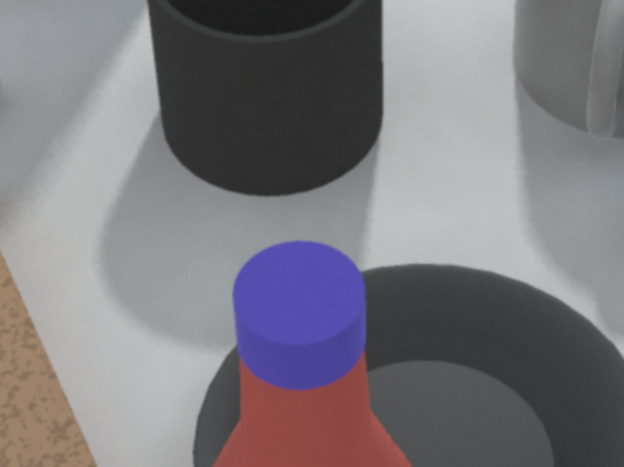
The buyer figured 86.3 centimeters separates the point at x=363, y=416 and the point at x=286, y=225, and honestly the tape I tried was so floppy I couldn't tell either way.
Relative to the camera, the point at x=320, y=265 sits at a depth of 50.5 centimeters.
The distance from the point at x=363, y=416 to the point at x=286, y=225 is 29.1 centimeters.
